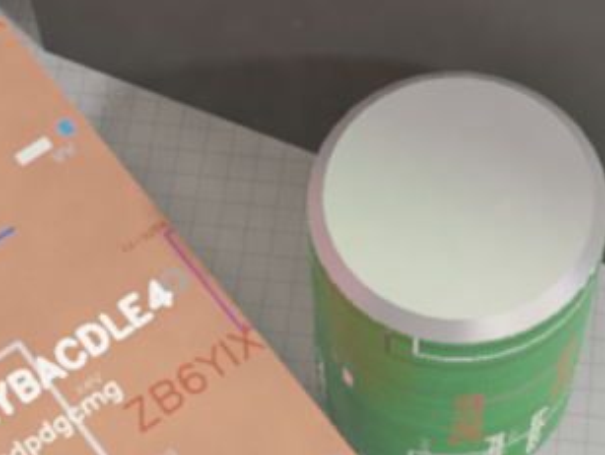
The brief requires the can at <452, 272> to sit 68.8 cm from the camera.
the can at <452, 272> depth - 50.9 cm
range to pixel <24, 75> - 62.4 cm
